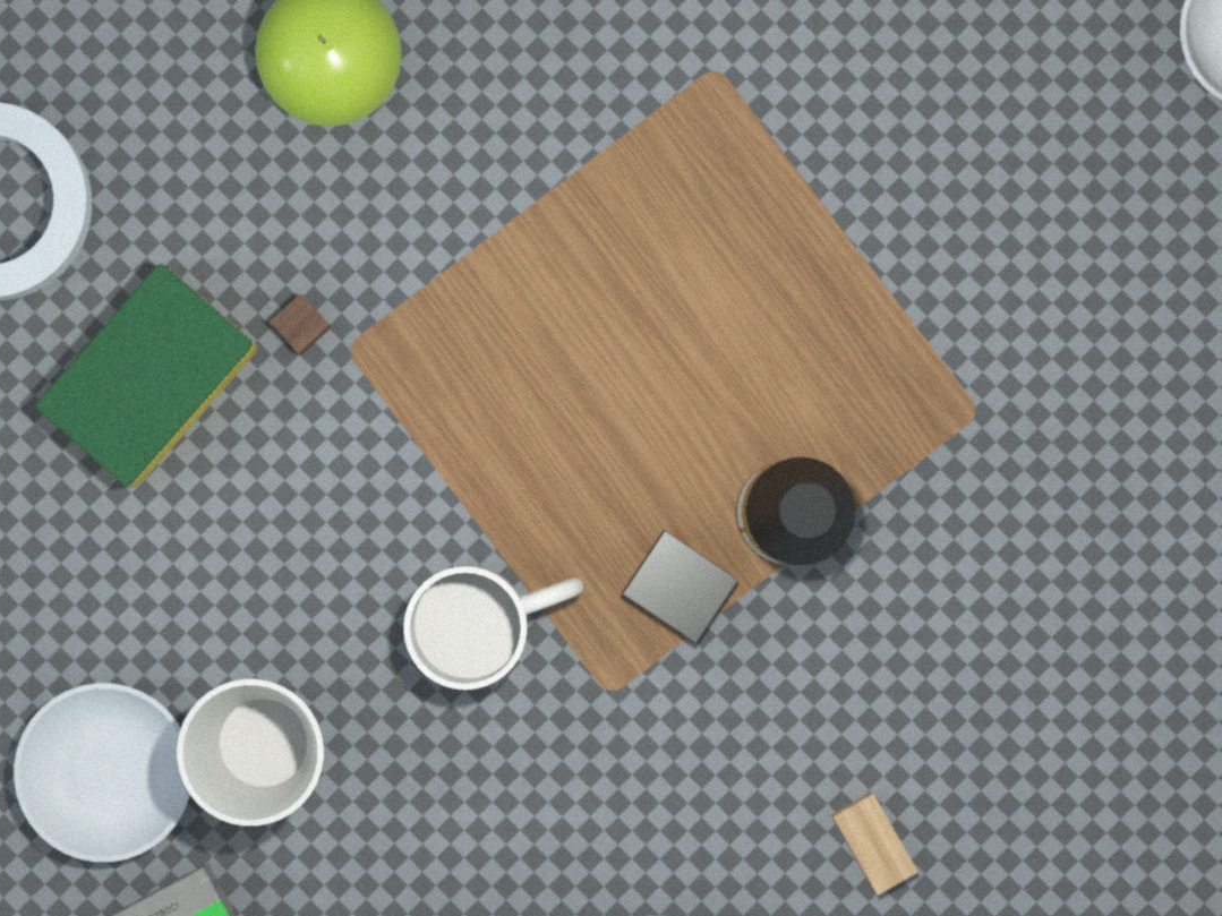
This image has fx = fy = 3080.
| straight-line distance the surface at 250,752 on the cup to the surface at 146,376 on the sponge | 0.2 meters. |
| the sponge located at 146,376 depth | 1.8 meters. |
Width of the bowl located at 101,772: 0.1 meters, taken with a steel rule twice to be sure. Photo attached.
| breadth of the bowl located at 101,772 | 0.1 meters. |
